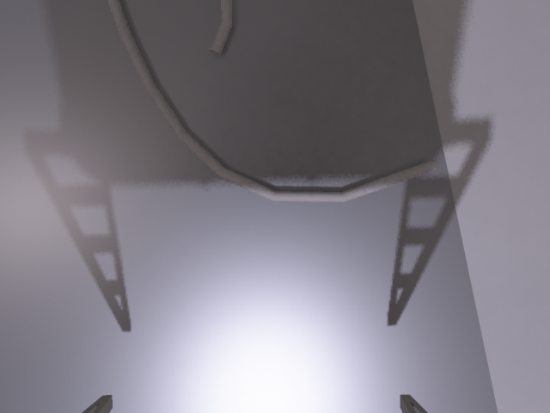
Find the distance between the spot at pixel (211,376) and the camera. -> 18.1 centimetres.
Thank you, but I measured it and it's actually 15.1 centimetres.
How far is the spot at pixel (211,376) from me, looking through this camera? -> 15.1 centimetres.
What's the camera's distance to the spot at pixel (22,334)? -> 14.9 centimetres.
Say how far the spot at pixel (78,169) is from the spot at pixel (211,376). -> 8.1 centimetres.
